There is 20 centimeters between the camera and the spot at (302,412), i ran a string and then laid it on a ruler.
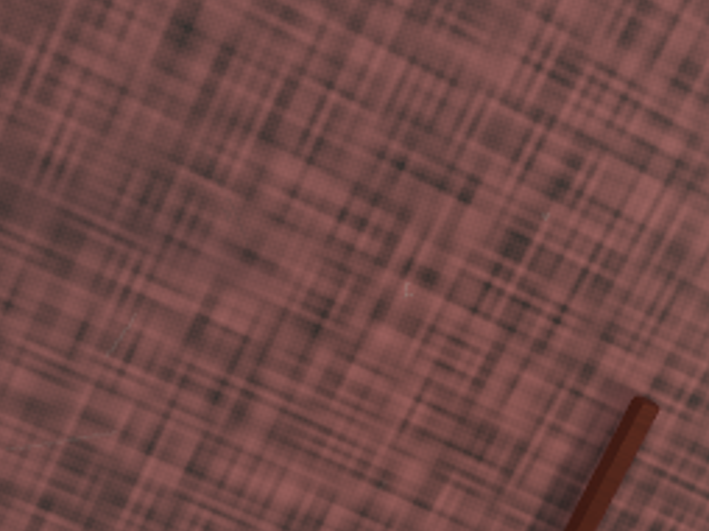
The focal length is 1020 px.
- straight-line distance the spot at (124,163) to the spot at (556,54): 8 centimeters
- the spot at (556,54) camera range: 18 centimeters
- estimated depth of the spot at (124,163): 19 centimeters
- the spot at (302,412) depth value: 20 centimeters
